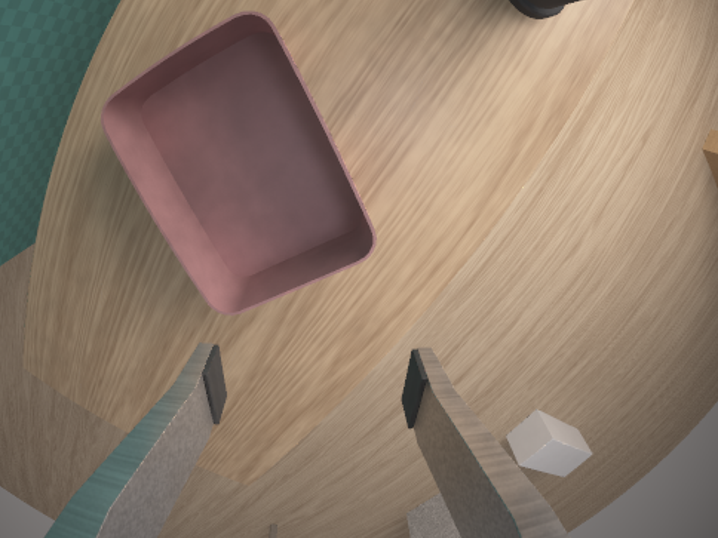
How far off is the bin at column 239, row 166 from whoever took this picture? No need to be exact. It's 15 in away.
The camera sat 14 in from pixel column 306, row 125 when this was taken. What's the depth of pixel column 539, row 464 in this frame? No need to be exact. Depth: 58 in.
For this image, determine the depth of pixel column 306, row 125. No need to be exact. 14 in.
